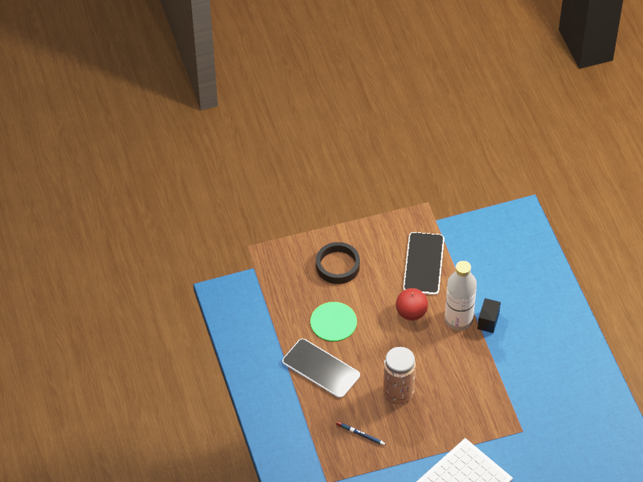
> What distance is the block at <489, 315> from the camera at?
around 4.12m
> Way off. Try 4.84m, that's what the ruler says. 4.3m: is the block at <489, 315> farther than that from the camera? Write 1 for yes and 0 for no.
1
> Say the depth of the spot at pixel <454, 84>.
around 6.64m
